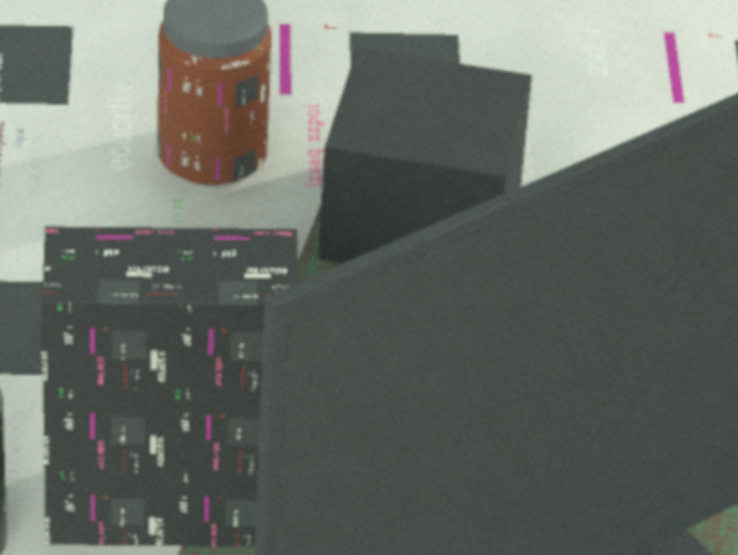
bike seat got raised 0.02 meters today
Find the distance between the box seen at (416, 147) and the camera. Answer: About 2.29 meters
